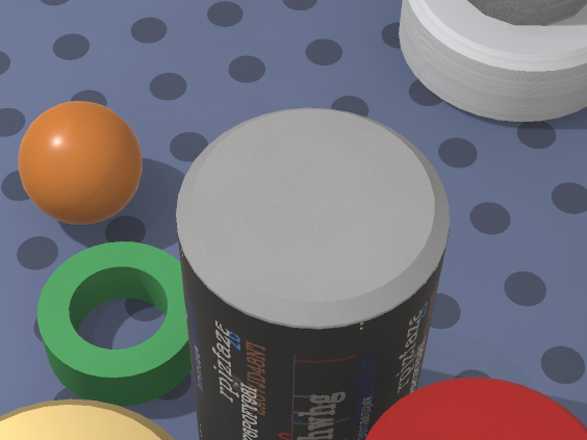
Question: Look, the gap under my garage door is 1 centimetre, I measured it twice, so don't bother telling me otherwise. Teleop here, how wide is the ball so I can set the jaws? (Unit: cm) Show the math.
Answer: Distance ≈ 42.2 cm
Opposite edges: (18, 162), (142, 162)
Span in pixels = 142 - 18 = 124 px
Focal length ≈ 1250 px
Physical span = distance · span in pixels / focal length = 42.2 · 124 / 1250 = 4.2 cm
